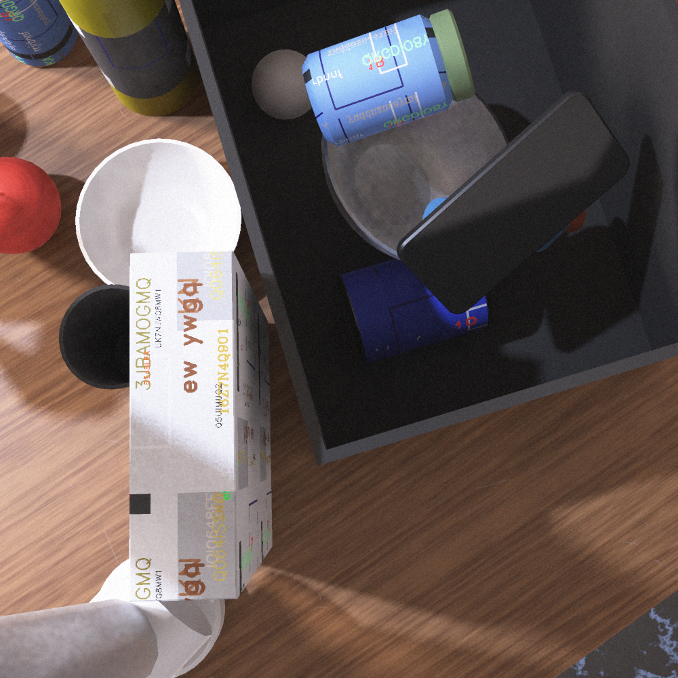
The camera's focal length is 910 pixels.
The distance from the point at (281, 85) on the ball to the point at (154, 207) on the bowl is 15 cm.
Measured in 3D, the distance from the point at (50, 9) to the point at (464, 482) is 50.9 cm.
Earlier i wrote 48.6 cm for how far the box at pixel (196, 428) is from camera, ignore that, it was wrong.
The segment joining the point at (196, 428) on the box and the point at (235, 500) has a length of 4.3 cm.
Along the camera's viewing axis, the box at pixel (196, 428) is 48.3 cm out.
